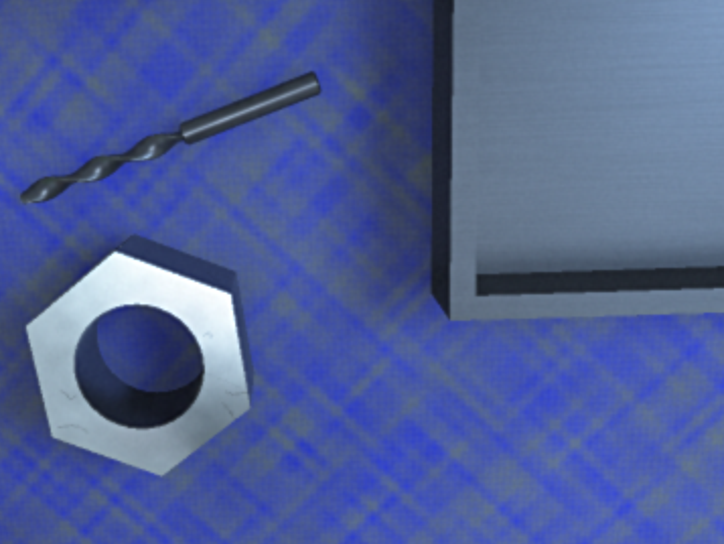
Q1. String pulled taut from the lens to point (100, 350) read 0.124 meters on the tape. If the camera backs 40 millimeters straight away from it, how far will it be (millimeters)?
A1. That comes to 164 millimeters.

